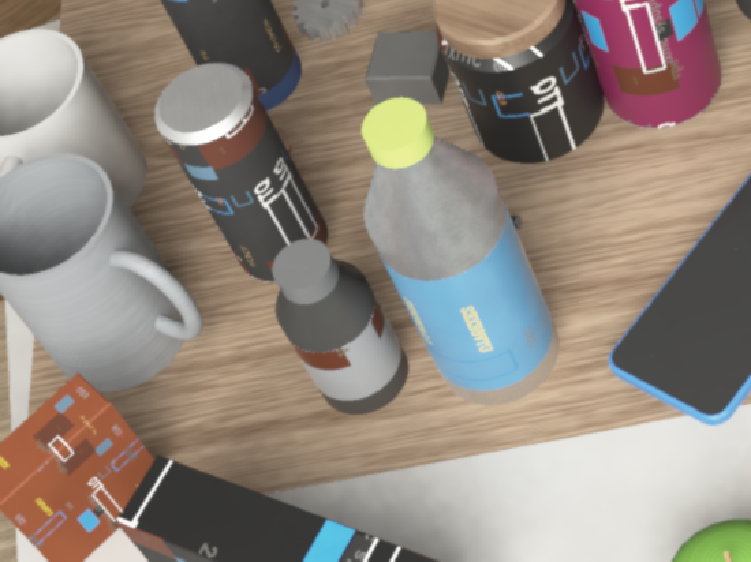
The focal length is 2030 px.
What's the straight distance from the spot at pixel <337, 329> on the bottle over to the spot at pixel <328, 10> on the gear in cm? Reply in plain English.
About 28.7 cm apart.
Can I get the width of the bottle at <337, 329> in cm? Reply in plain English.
It's about 4.8 cm across.
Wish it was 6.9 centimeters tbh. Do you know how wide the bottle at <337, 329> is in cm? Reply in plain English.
Somewhere near 4.8 cm.
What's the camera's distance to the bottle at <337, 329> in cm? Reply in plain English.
About 100 cm from the camera.
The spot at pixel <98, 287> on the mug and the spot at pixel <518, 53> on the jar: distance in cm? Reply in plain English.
Somewhere around 24.8 cm.
